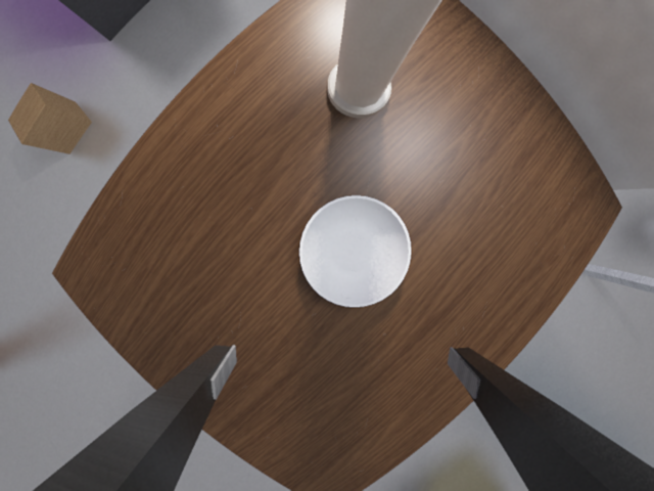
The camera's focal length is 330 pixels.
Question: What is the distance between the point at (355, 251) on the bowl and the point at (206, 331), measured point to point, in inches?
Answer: 10 inches

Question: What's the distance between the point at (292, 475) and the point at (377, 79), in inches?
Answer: 24.8 inches

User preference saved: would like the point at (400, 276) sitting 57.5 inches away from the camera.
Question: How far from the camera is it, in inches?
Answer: 17 inches

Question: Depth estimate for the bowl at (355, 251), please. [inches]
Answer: 18 inches

